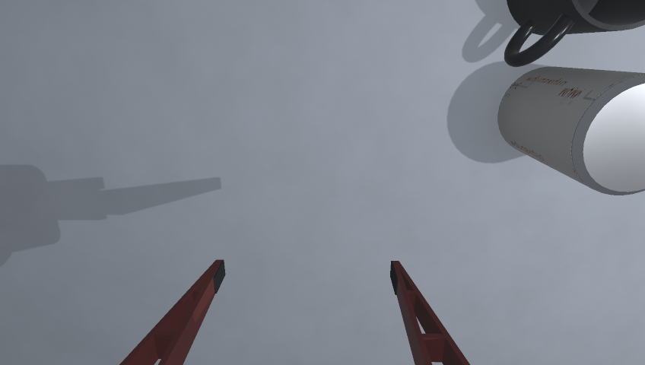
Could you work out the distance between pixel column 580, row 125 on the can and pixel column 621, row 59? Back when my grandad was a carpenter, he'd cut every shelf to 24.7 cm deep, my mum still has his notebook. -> around 14.7 cm
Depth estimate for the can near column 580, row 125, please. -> around 21.7 cm
